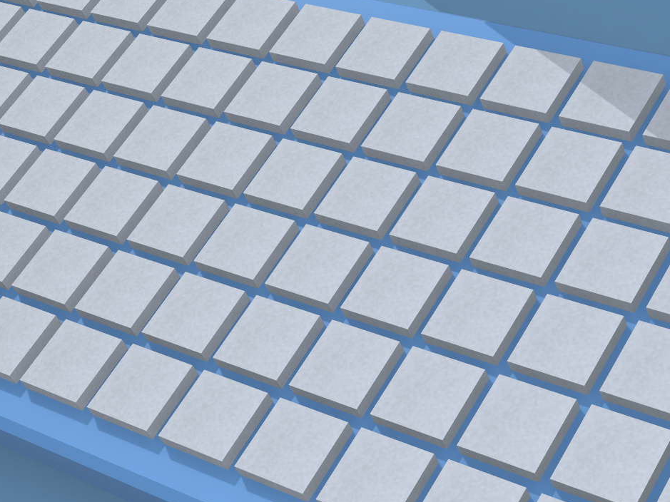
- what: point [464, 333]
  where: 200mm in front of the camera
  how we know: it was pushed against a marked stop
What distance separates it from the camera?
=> 200mm
